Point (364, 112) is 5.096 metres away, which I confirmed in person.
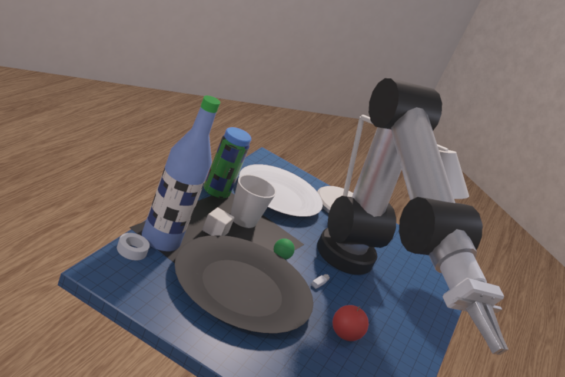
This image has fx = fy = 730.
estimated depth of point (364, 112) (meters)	5.096
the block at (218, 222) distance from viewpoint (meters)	1.44
